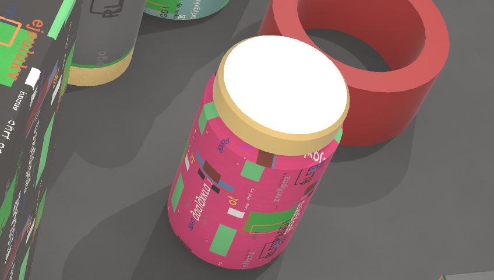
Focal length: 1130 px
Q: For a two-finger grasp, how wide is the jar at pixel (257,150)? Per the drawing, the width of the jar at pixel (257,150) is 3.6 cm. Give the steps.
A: Actual size = 3.6 cm (as stated)
Answer: 3.6 cm
